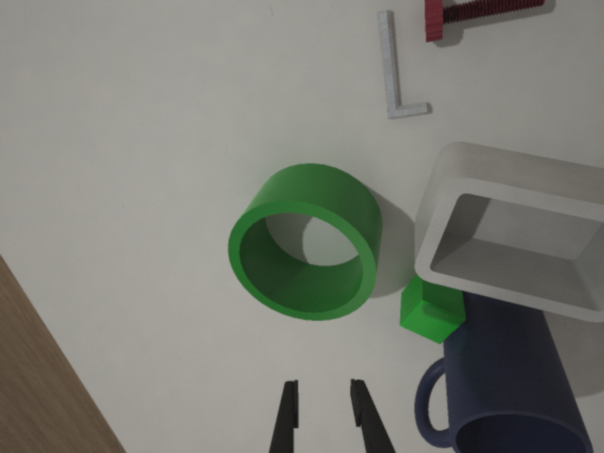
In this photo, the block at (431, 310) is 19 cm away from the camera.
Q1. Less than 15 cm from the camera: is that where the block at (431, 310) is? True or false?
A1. False

